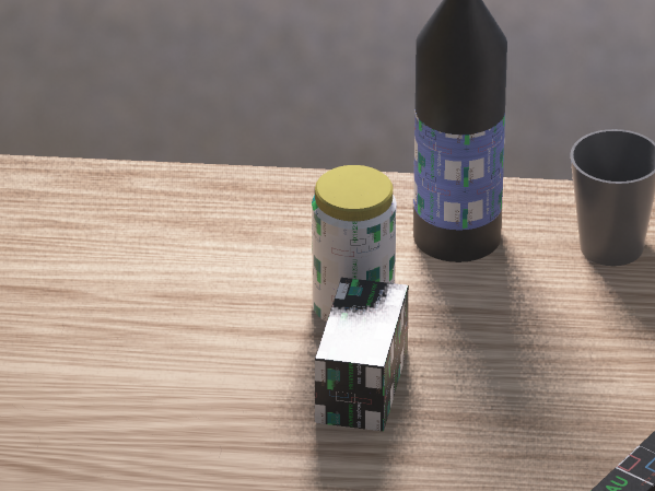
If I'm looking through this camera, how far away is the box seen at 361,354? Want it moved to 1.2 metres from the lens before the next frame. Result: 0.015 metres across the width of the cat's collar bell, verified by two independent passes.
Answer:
approx. 3.71 metres
